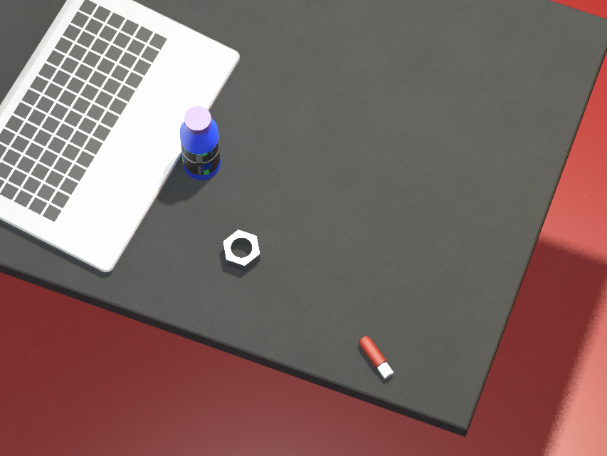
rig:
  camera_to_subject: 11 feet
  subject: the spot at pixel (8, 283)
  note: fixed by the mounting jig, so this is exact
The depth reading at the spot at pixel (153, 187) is 9.2 feet.
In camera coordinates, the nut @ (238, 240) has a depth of 9.1 feet.
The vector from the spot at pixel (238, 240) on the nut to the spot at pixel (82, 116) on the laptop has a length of 0.7 feet.
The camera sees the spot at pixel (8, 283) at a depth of 11 feet.
